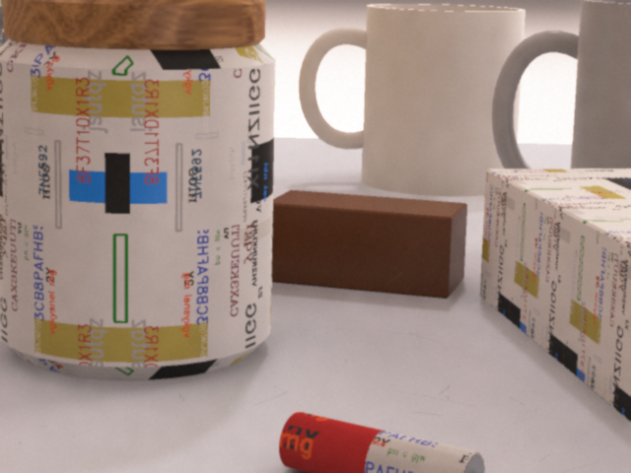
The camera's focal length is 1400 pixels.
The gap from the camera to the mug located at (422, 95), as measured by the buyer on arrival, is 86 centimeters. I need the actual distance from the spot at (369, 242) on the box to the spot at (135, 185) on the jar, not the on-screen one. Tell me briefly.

Straight line: 17.4 centimeters.

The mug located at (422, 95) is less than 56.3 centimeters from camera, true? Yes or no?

no

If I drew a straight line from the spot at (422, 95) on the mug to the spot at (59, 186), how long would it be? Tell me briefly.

42.1 centimeters

